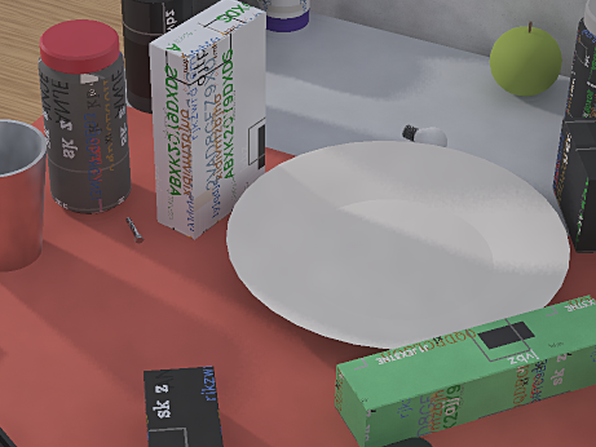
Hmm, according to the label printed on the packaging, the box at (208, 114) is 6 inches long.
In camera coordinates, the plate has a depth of 40 inches.
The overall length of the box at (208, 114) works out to 6 inches.
